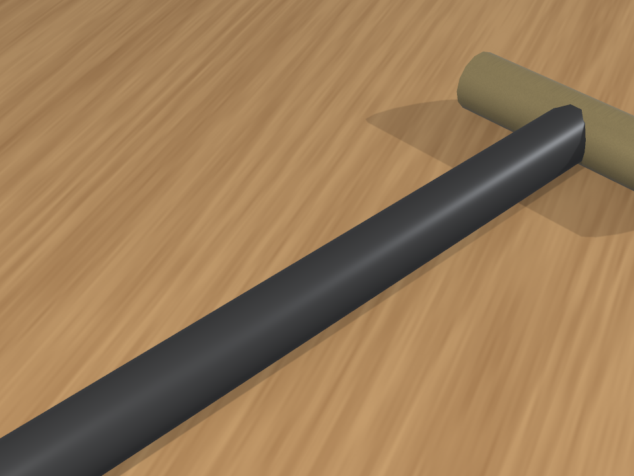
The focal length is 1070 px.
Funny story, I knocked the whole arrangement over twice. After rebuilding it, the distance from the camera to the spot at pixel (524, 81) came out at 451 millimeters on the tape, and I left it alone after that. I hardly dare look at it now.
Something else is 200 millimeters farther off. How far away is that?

651 millimeters.

